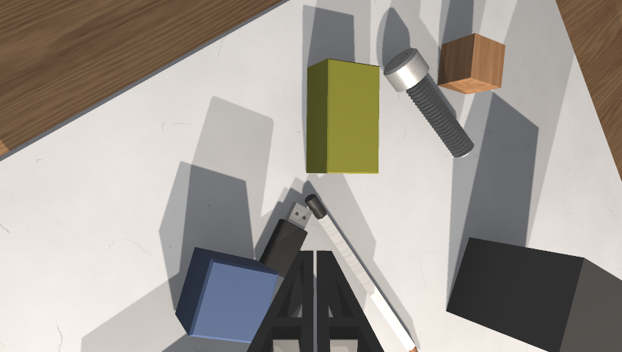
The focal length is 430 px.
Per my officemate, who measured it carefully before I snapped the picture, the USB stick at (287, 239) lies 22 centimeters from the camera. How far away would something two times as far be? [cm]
44 cm.
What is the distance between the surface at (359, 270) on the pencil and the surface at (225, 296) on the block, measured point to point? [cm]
~8.9 cm.
